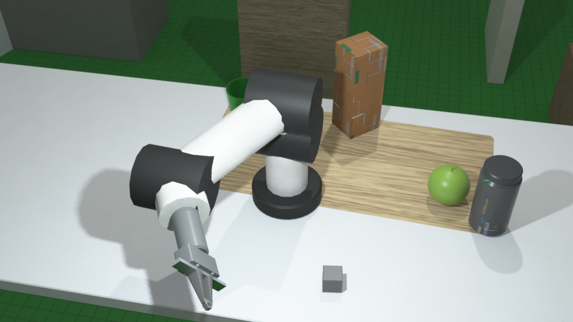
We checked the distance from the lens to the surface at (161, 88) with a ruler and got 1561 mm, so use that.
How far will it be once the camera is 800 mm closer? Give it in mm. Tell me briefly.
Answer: That would be 761 mm.
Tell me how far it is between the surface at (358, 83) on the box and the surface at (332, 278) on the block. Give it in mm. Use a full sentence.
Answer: The 3D distance between the surface at (358, 83) on the box and the surface at (332, 278) on the block comes to 422 mm.
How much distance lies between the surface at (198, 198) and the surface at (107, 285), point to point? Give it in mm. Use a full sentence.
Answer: The Euclidean distance from the surface at (198, 198) to the surface at (107, 285) measures 274 mm.
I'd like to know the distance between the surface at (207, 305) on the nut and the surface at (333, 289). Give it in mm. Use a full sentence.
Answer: The direct distance between the surface at (207, 305) on the nut and the surface at (333, 289) works out to 288 mm.
